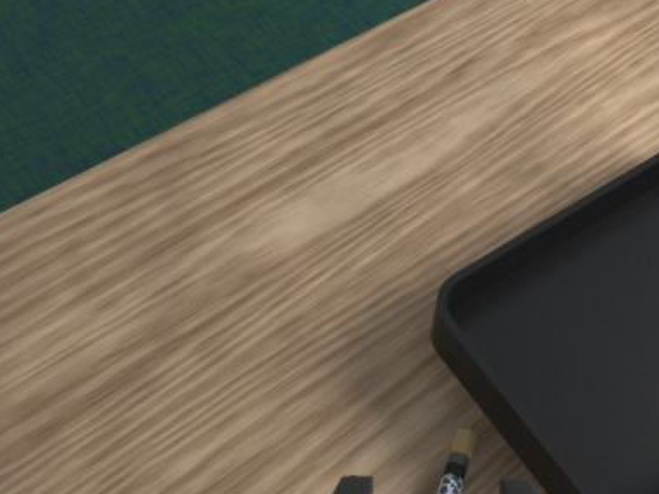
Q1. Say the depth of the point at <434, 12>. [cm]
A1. 45.3 cm.

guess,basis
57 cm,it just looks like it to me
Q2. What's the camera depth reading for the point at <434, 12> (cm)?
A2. 45.3 cm.

